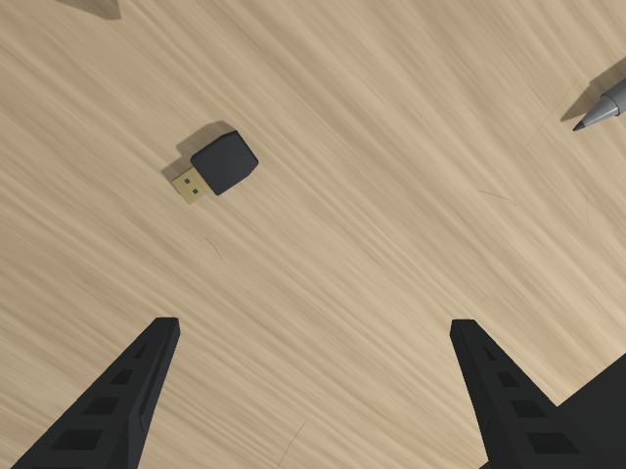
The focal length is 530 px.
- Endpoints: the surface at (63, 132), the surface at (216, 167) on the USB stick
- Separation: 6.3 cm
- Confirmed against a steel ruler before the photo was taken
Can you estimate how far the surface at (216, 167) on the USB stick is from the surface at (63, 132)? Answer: 6.3 cm
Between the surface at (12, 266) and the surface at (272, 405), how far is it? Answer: 13.9 cm
